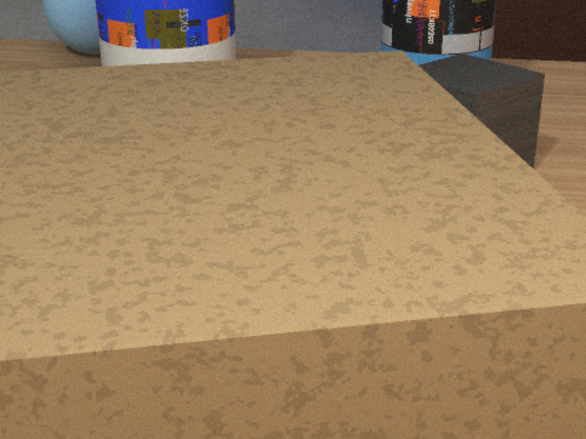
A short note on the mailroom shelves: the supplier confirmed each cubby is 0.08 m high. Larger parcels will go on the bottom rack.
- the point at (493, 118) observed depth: 0.428 m
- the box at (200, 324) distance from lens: 0.213 m
